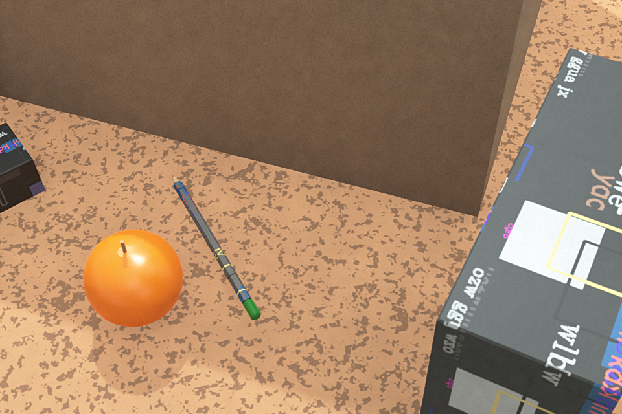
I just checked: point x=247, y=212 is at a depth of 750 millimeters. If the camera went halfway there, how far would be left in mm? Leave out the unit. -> 375
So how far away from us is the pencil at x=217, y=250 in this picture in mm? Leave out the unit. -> 714
